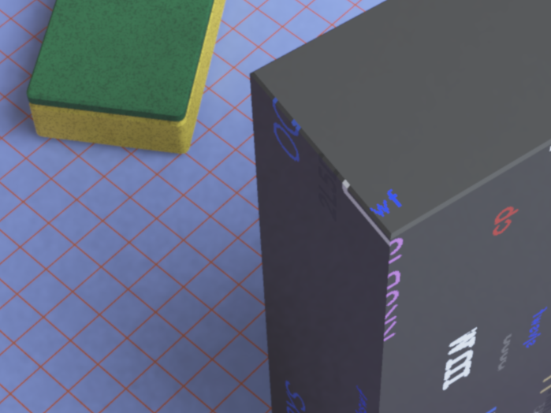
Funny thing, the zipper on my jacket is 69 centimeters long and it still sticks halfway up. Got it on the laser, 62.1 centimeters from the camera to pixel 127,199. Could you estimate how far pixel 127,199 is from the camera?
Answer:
62.1 centimeters
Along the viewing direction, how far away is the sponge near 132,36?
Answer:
63 centimeters
